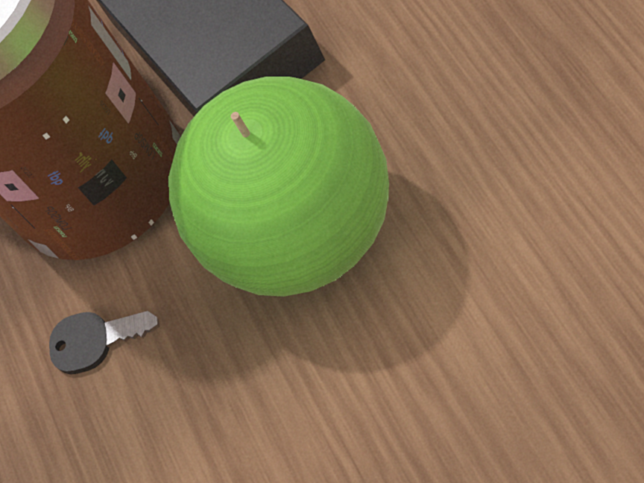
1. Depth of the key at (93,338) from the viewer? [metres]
0.45 m
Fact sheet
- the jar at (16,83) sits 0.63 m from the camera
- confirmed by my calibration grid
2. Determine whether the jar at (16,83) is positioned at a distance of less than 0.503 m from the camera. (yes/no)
no
